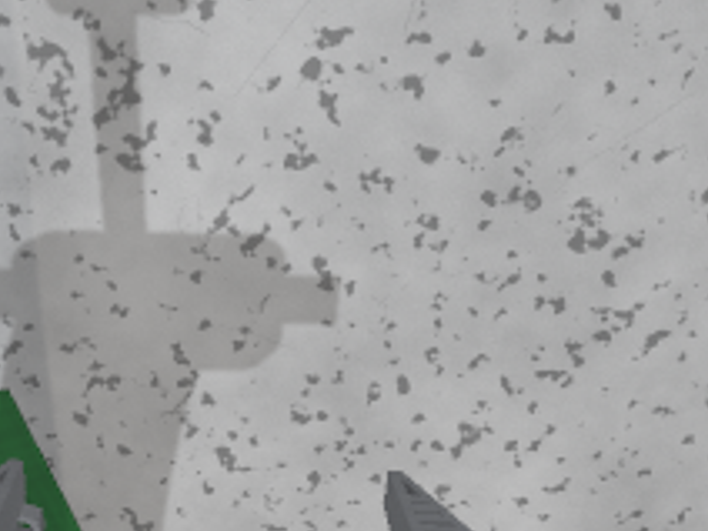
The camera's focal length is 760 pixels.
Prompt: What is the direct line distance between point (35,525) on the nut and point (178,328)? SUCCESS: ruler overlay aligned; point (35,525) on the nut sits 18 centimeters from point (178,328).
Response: Straight line: 18 centimeters.

